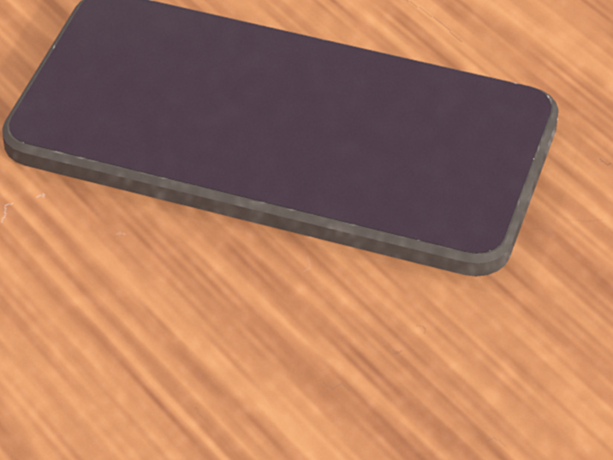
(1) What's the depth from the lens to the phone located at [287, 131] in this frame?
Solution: Roughly 22.5 inches
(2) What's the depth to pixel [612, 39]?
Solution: Roughly 23.9 inches
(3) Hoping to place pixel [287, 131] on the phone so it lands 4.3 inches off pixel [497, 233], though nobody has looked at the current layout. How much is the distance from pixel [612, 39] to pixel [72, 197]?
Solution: Roughly 6.4 inches
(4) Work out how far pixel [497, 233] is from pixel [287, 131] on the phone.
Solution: Roughly 2.6 inches
